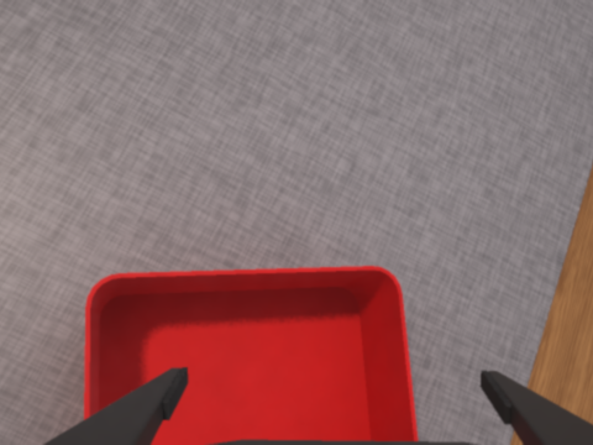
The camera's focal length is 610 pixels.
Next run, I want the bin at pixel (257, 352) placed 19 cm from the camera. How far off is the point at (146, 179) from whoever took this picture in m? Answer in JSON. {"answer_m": 0.382}
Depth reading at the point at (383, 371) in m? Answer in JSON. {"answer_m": 0.352}
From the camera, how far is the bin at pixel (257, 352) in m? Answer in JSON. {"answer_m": 0.369}
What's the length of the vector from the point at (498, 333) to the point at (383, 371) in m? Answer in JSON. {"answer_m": 0.109}
